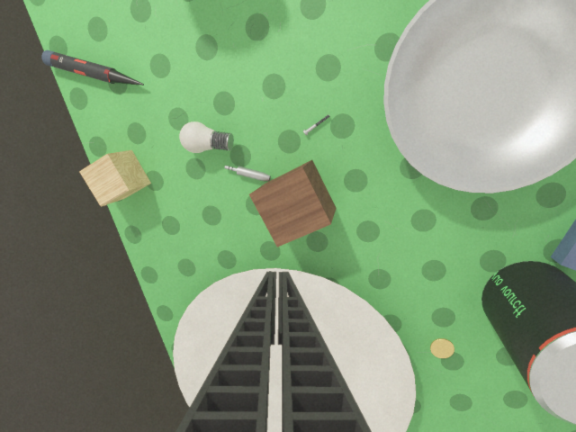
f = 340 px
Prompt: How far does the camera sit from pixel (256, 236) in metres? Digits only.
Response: 0.357

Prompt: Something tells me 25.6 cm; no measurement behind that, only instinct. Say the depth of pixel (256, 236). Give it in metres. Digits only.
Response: 0.357

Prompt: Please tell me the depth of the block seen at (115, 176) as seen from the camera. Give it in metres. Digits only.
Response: 0.328

